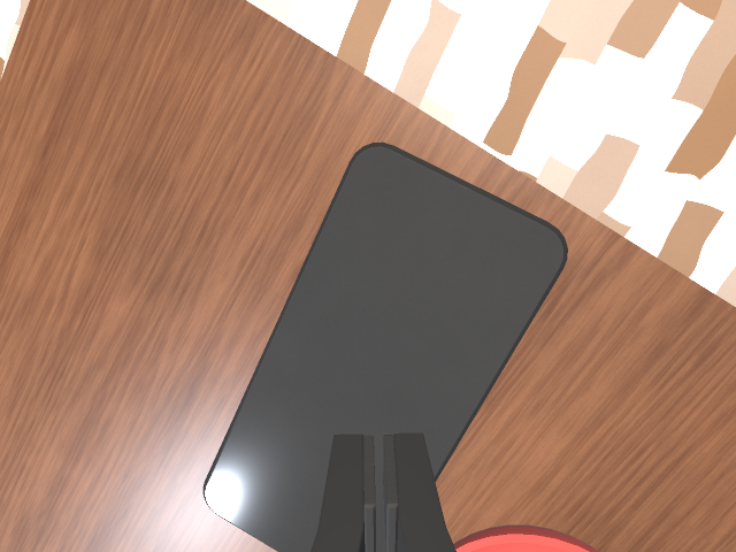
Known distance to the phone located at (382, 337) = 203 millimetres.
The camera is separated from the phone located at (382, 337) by 203 millimetres.
